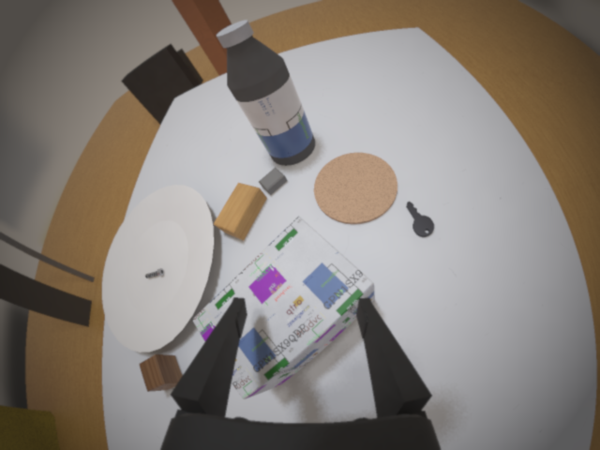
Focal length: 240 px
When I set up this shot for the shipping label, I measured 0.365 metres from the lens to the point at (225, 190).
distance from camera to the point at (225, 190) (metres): 0.365
